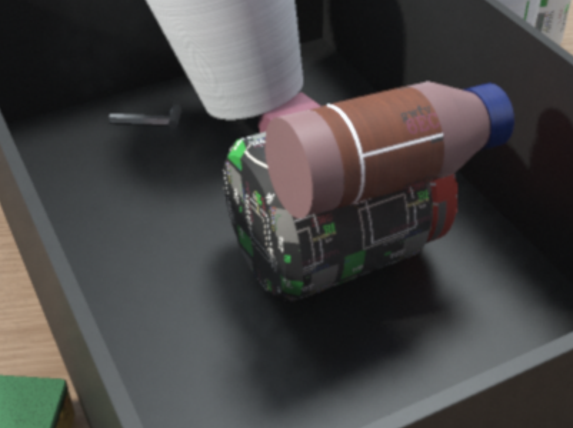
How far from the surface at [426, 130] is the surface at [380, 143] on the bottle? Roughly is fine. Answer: The direct distance between the surface at [380, 143] on the bottle and the surface at [426, 130] works out to 0.02 meters.
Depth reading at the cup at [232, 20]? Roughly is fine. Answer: The depth of the cup at [232, 20] is 0.49 meters.
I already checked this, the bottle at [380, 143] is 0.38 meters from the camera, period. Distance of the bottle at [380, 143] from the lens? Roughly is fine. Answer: The scene depth at the bottle at [380, 143] is 0.38 meters.
